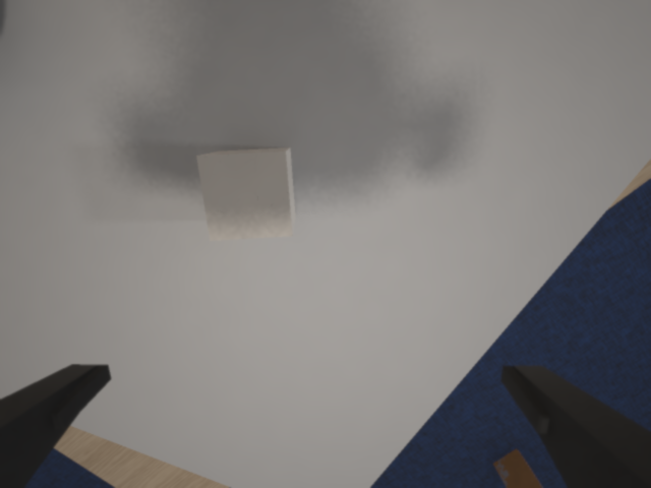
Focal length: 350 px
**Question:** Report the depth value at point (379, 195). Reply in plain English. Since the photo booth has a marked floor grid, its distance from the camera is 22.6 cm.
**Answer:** 22.6 cm.

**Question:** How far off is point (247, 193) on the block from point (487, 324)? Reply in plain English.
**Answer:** It comes to 20.1 cm.

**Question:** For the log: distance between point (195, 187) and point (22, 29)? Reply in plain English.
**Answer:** 12 cm

